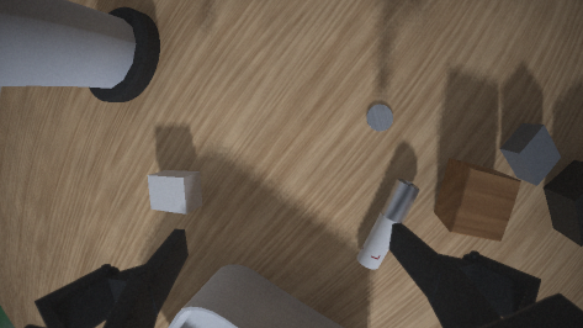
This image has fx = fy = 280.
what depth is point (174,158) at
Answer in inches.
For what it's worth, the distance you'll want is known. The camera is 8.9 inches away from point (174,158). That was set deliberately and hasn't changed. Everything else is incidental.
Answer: 8.9
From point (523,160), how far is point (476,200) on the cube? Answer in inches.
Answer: 1.9
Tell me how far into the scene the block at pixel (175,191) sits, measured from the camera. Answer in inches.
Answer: 7.9
